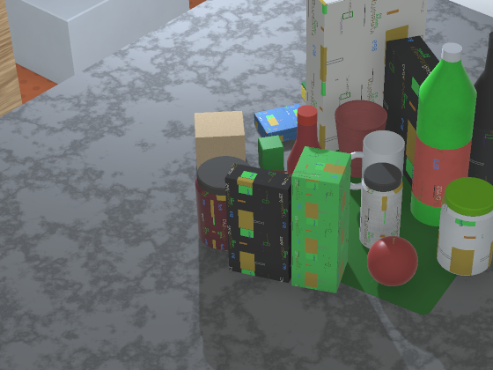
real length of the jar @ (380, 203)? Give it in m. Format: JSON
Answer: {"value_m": 0.12}
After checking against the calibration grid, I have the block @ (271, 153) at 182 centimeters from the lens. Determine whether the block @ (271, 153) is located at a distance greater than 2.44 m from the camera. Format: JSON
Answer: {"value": false}
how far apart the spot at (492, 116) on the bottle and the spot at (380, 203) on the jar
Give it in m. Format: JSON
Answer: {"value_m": 0.21}
